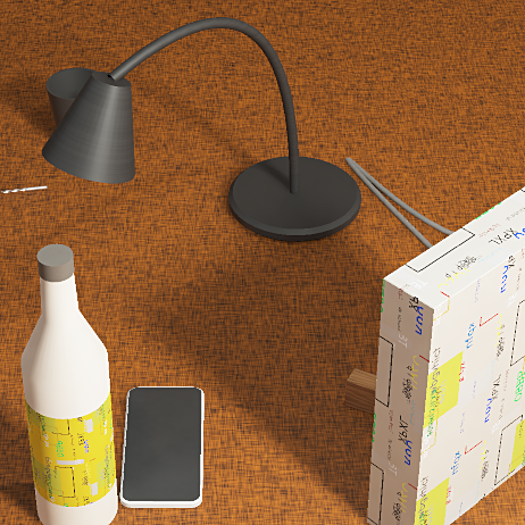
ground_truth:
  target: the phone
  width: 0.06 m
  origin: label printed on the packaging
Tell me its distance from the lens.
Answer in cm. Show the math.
Physical span ≈ 6.0 cm (from the question)
Edge pixels: (123, 447), (203, 448)
Span in the image = √((203 - 123)² + (448 - 447)²) = 80 px
Focal length ≈ 1660 px
Distance from the camera = focal length × physical span / span in the image = 1660 × 6.0 / 80 = 124.5 cm
